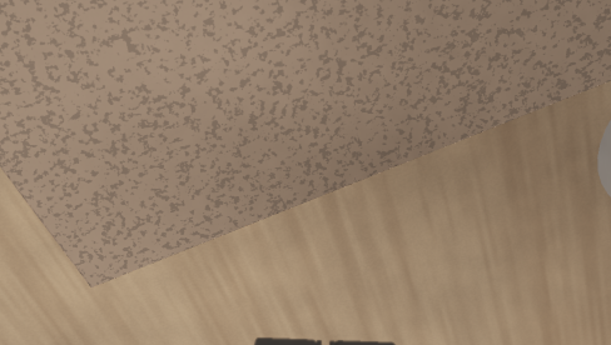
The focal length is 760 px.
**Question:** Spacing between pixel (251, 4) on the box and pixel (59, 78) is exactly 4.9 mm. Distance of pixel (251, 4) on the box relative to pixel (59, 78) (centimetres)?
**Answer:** That 4.9 mm doesn't fit this picture. I'd estimate 4.9cm.

